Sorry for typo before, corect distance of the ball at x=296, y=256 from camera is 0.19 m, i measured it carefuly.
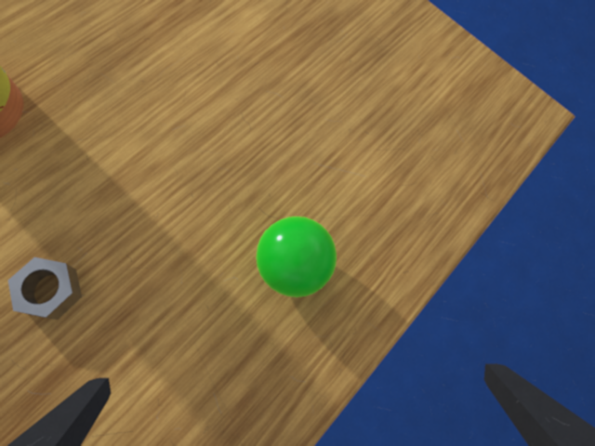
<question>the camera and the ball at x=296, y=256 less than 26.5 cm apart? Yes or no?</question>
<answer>yes</answer>
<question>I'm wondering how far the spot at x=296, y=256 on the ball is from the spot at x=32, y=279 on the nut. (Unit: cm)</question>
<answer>Straight line: 12.6 cm.</answer>
